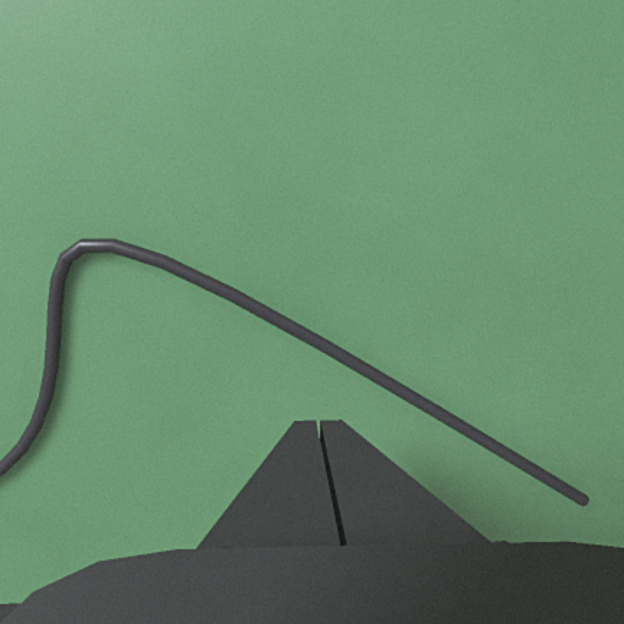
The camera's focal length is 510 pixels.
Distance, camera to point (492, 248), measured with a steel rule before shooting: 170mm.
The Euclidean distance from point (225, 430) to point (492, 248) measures 109mm.
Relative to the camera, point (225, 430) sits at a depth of 181mm.
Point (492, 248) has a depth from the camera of 170mm.
